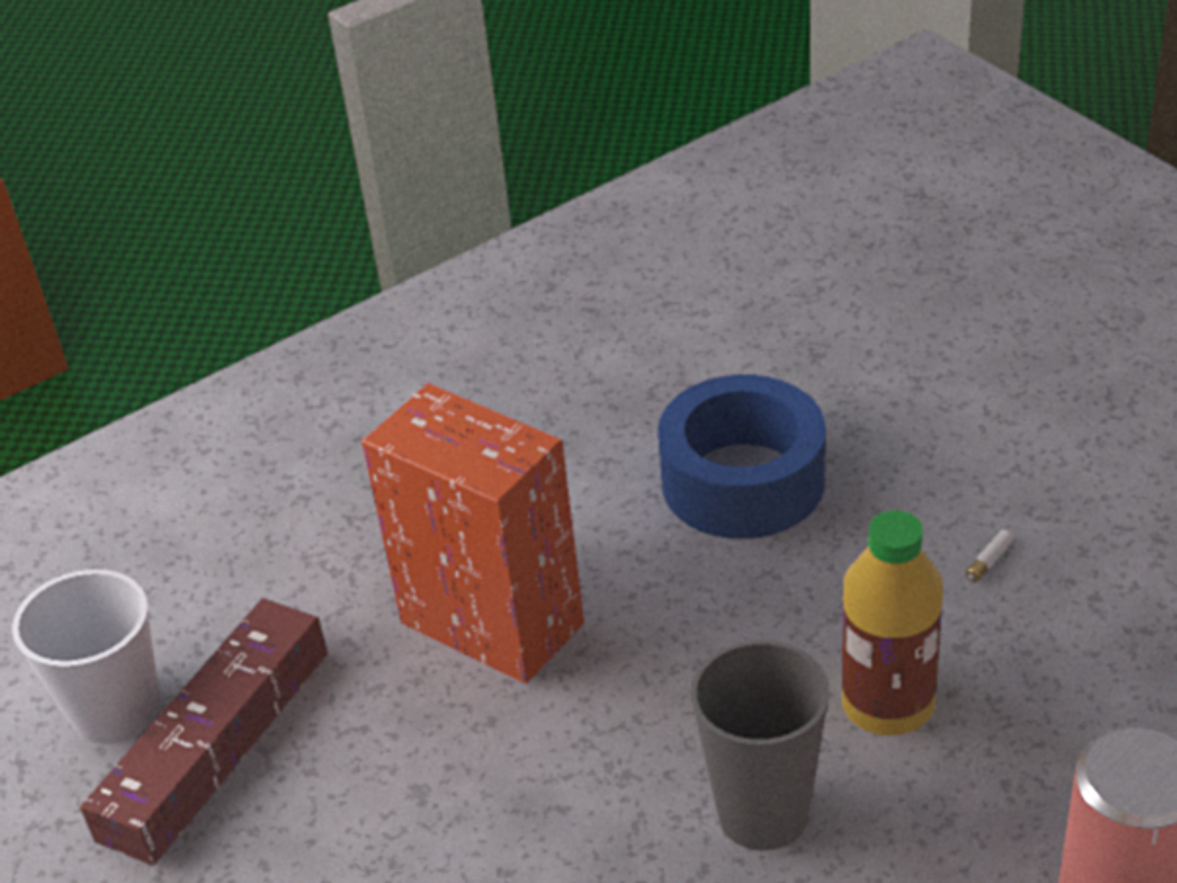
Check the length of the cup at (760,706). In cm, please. About 11.8 centimeters.
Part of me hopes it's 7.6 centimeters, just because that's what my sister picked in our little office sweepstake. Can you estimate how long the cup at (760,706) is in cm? About 11.8 centimeters.
